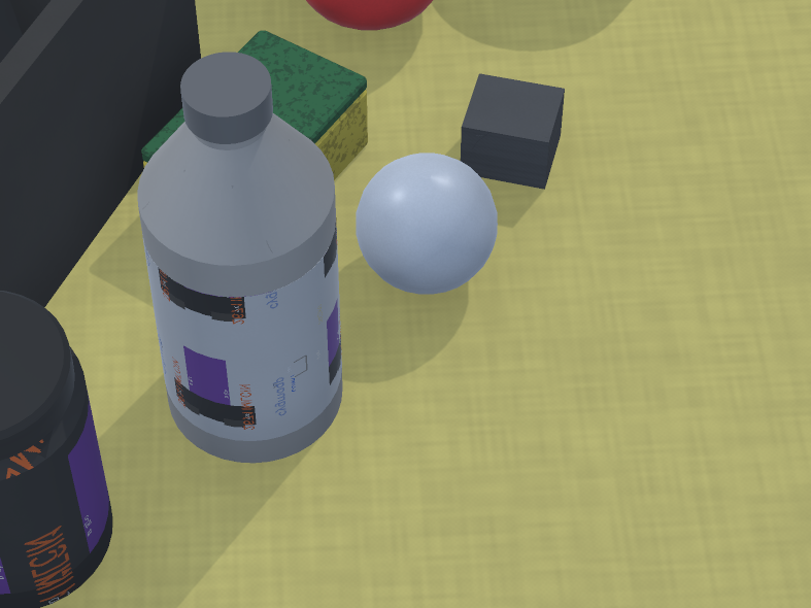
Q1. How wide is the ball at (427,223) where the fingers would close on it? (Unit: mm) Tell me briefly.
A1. 55 millimeters wide.

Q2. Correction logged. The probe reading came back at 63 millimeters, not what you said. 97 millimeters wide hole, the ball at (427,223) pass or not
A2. yes

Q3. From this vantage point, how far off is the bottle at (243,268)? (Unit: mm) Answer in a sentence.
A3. The camera is 792 millimeters from the bottle at (243,268).

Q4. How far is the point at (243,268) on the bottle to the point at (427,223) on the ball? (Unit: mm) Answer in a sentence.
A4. I get 139 millimeters.

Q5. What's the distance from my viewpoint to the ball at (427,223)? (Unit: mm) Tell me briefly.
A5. 903 millimeters from the camera.

